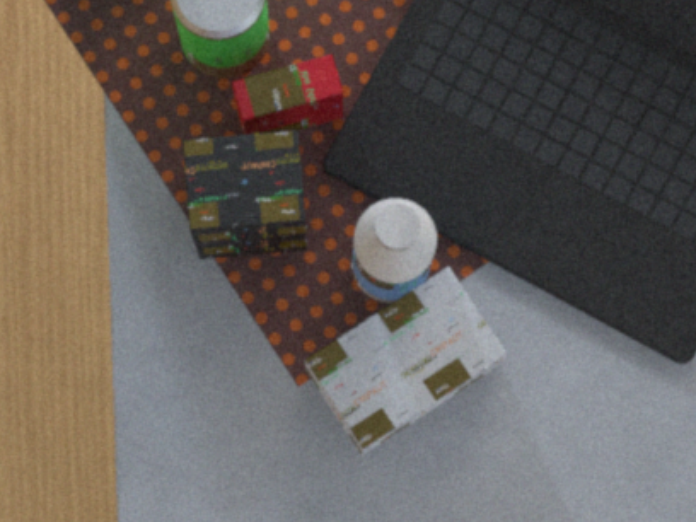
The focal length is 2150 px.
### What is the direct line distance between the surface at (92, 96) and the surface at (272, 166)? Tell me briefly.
Just about 106 cm.

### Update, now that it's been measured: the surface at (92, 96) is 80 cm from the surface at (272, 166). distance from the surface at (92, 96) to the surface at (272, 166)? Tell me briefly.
I get 80 cm.

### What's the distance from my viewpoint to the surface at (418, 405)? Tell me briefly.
That's 112 cm.

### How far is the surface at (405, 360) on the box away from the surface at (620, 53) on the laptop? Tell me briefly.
I get 22 cm.

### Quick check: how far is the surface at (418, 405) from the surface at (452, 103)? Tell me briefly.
Straight line: 18 cm.

